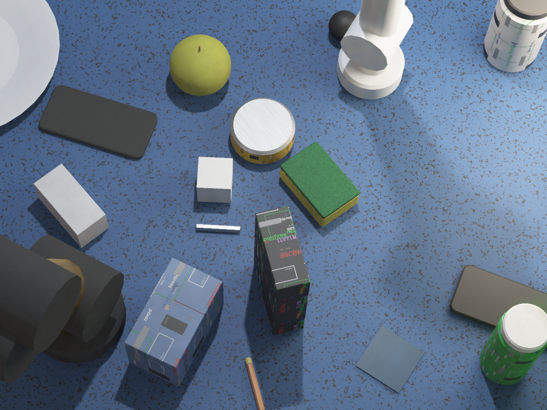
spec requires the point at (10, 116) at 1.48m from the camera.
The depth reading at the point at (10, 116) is 1.64m.
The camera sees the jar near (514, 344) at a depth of 1.41m.
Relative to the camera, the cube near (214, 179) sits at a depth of 1.59m.
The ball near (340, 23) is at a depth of 1.69m.
